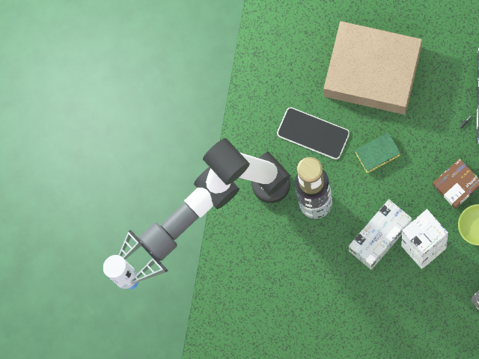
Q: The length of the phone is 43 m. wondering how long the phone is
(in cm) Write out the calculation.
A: 43 m can't be right, so I'll go by the picture.
Depth ≈ 555.7 cm
Edge pixels: (282, 121), (344, 145)
Apparent size = √((344 - 282)² + (145 - 121)²) = 66 px
Focal length ≈ 2470 px
Physical size = depth · apparent size / focal length = 555.7 · 66 / 2470 = 14.8 cm
